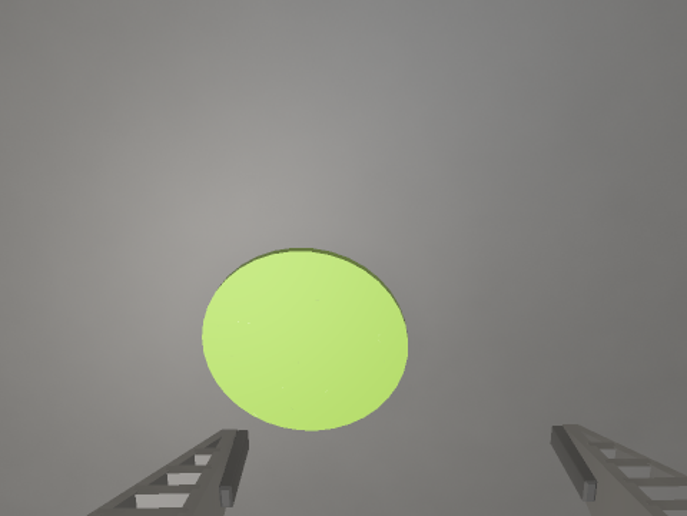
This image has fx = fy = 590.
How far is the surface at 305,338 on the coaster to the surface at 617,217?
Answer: 13.7 cm
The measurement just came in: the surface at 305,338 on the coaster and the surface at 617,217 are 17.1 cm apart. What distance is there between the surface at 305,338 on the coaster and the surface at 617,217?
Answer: 17.1 cm
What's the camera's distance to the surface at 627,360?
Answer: 32.1 cm
